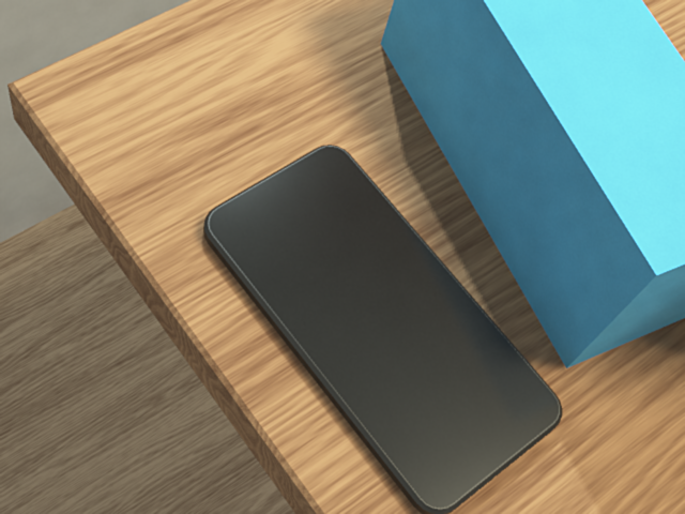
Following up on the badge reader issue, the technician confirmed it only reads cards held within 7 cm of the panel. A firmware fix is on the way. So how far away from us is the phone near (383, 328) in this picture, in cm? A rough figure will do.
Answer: About 41 cm
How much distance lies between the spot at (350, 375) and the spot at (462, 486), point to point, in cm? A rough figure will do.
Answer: About 6 cm
